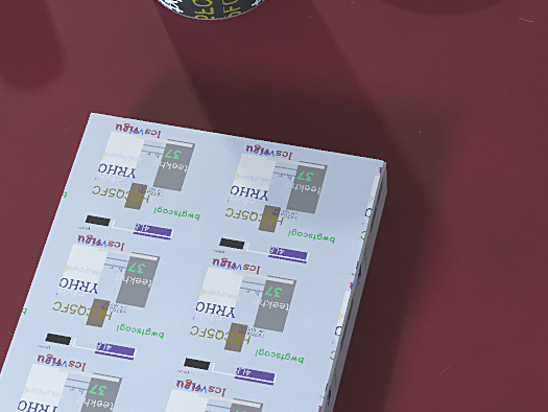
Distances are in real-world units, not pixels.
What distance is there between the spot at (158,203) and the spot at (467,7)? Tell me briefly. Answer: Estimated: 7.3 inches.
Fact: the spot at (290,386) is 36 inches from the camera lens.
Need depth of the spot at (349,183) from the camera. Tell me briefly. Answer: The depth is 38.1 inches.
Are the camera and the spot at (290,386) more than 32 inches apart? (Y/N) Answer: Y
